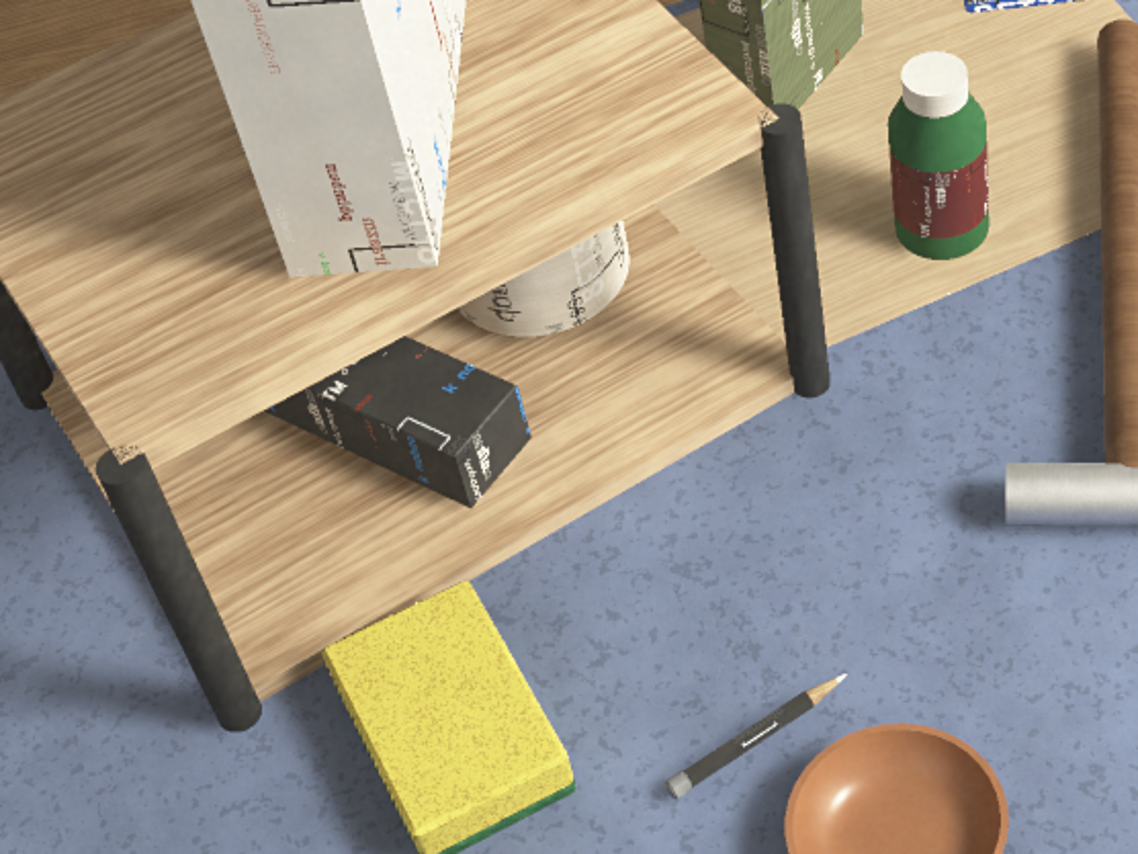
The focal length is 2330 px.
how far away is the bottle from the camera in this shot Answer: about 41.9 inches
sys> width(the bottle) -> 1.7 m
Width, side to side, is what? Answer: Roughly 1.7 inches. The 1.7 m figure must have the wrong number or unit.
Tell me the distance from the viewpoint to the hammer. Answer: about 40.8 inches
